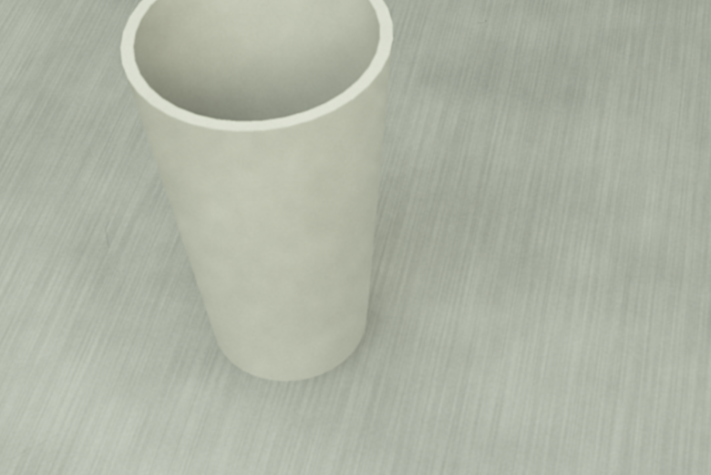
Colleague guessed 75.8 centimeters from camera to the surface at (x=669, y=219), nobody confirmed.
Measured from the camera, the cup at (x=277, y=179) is 33.2 centimeters away.
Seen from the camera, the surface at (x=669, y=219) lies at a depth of 44.3 centimeters.
